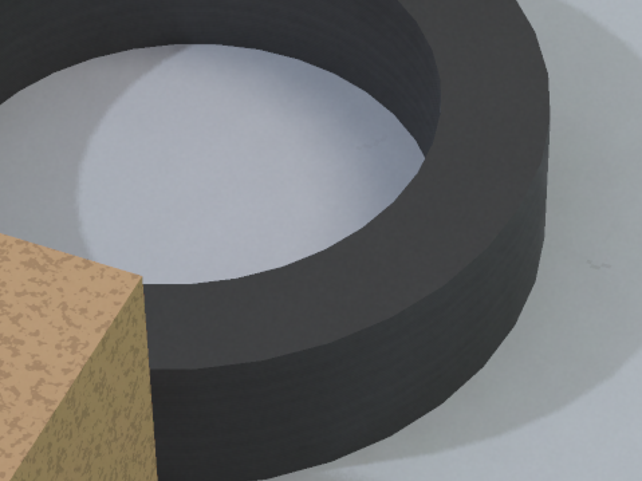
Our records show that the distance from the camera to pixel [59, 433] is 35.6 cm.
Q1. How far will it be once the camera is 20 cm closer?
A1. 15.6 cm.

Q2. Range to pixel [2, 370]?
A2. Around 35.7 cm.

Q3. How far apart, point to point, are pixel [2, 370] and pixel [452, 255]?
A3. Around 9.9 cm.

